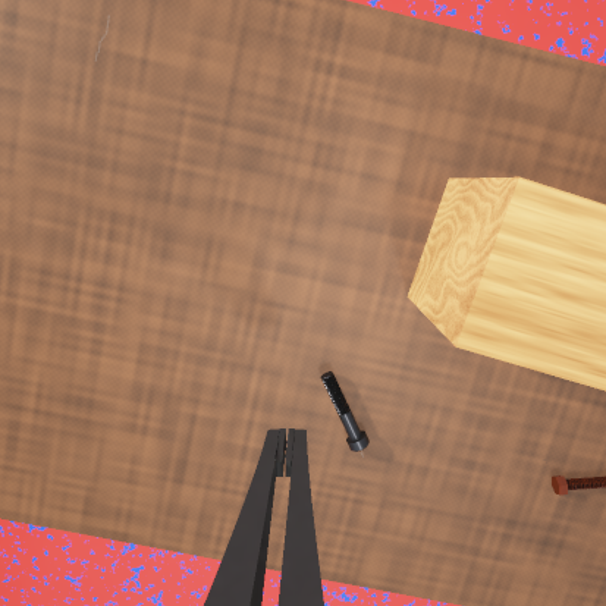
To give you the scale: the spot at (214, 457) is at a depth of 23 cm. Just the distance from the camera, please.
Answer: Depth: 23 cm.
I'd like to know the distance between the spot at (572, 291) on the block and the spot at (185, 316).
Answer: Straight line: 14.4 cm.
